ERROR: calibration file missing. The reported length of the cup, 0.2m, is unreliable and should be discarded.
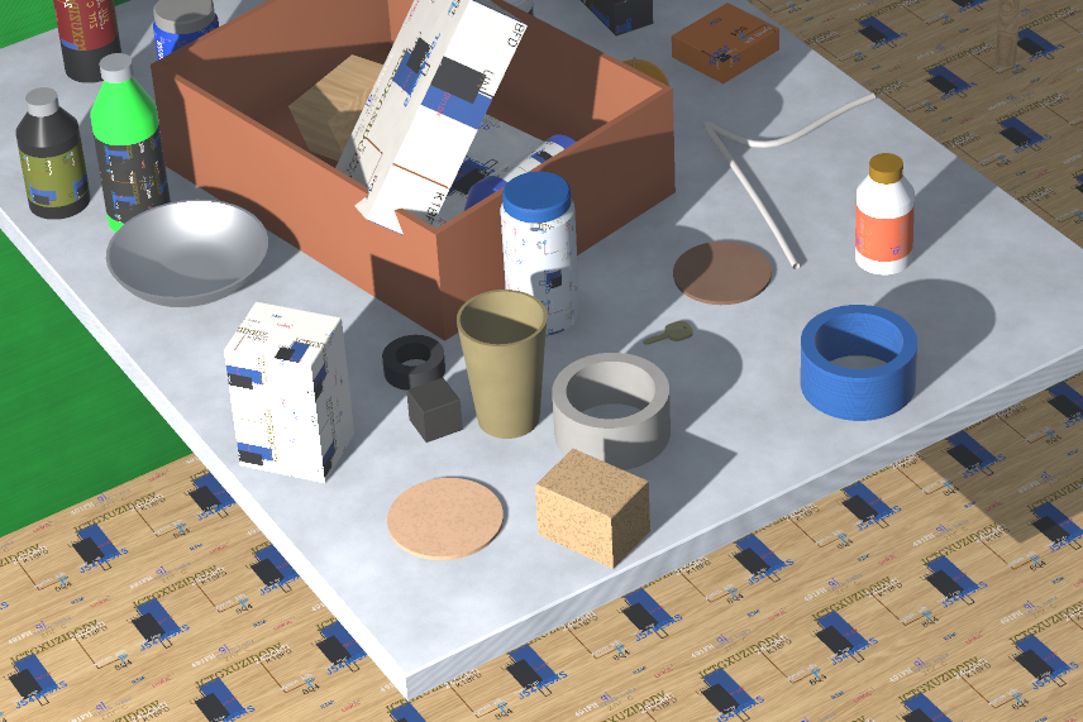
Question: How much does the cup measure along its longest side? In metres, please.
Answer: The true length of the cup, not its pixel size, is 0.13m.

